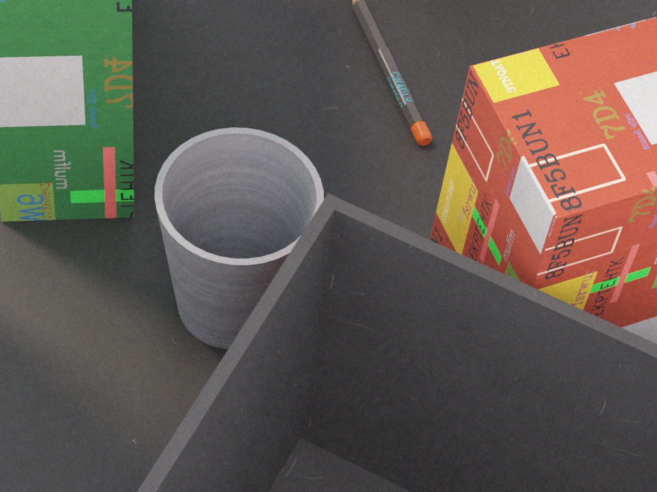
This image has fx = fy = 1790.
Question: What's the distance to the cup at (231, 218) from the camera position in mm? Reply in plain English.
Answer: The camera sees the cup at (231, 218) at a depth of 780 mm.

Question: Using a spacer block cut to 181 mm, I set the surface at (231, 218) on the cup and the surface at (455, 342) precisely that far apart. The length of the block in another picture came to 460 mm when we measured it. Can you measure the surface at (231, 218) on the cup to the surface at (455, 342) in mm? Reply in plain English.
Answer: Between the surface at (231, 218) on the cup and the surface at (455, 342), the distance is 181 mm.

